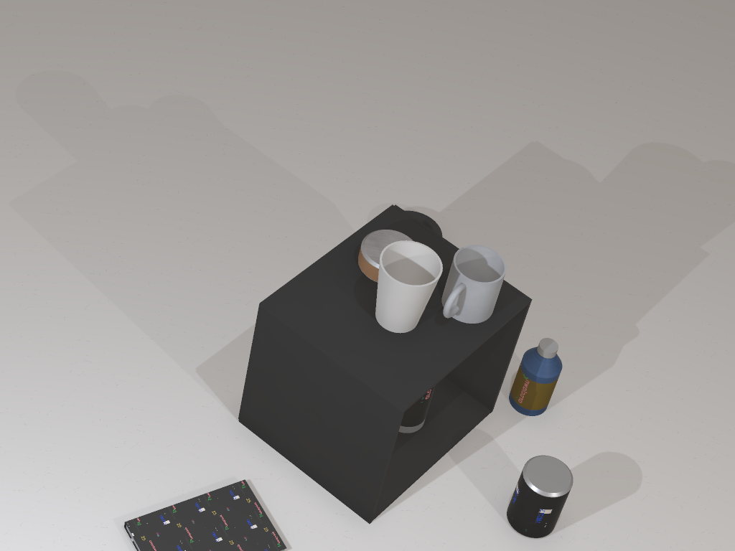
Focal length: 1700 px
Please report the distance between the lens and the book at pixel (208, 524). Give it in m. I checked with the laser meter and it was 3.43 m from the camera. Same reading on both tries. 3.43 m
